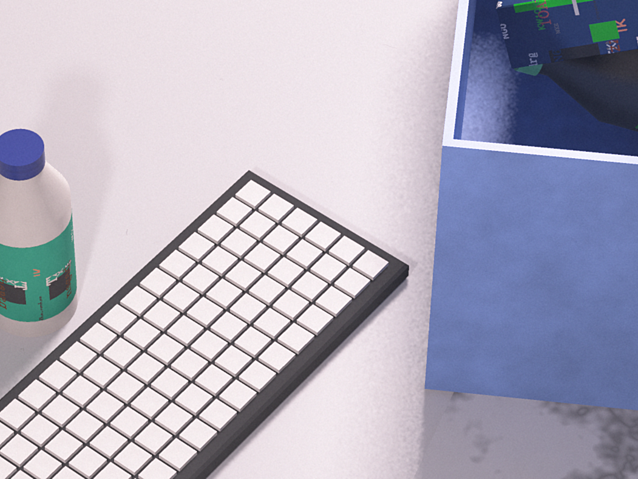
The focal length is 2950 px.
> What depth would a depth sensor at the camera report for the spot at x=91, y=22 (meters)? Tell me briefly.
That's 2.02 meters.
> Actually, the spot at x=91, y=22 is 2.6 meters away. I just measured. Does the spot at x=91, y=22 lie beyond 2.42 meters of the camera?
Yes
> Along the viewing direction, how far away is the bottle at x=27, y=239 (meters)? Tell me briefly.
It's 2.28 meters away.
